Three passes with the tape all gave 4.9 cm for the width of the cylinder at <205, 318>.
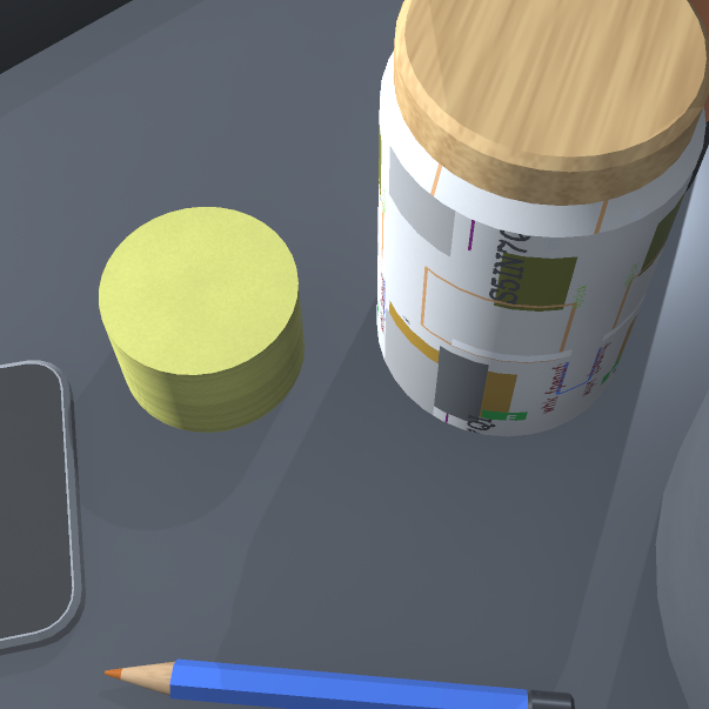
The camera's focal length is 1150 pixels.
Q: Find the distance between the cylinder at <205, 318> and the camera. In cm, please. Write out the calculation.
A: Physical size ~ 4.9 cm (from the question)
Endpoints: (106, 329), (300, 310)
Size in pixels = sqrt((300 - 106)**2 + (329 - 310)**2) = 195 px
Distance from the camera = focal length * physical size / size in pixels = 1150 * 4.9 / 195 = 28.9 cm
